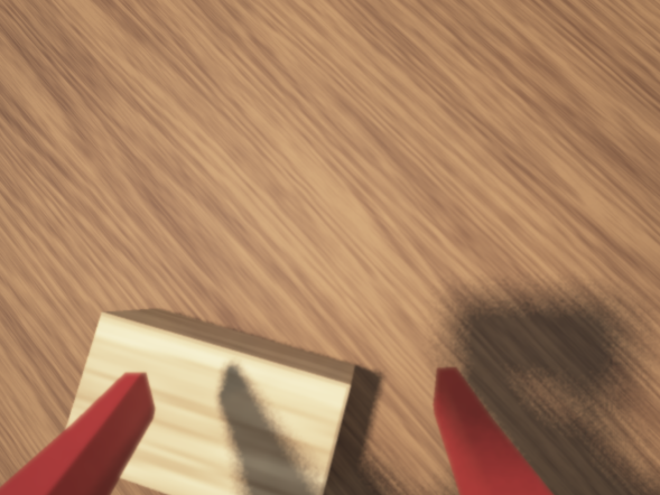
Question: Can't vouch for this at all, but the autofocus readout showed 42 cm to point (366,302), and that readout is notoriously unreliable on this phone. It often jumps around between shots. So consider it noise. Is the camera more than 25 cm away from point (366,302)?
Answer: no

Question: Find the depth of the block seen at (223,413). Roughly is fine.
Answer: 10 cm

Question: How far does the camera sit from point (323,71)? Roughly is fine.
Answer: 15 cm

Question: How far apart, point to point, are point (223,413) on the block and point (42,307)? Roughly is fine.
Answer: 10 cm

